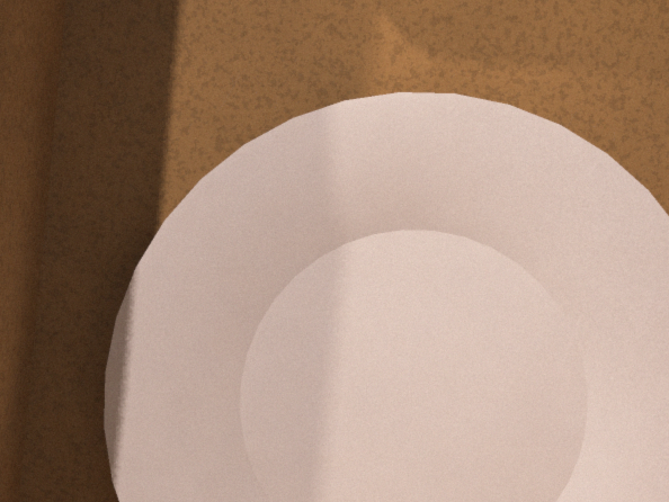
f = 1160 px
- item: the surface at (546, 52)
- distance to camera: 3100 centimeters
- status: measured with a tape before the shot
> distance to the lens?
About 38.3 centimeters, going by the photo. Is 3100 centimeters a typo?
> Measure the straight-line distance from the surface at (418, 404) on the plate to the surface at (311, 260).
approx 5.8 centimeters
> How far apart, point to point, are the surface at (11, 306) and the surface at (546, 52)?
About 18.8 centimeters apart.
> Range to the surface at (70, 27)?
The depth is 37.4 centimeters.
